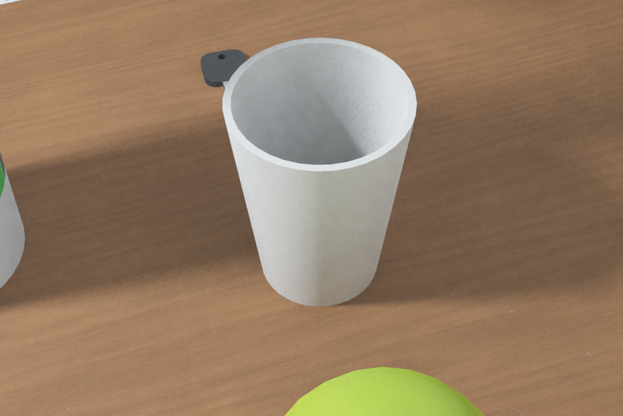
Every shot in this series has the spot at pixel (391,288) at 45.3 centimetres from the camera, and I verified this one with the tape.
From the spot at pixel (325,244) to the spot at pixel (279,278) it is 4 centimetres.
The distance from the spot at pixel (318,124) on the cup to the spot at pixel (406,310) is 8.4 centimetres.
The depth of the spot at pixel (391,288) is 45.3 centimetres.
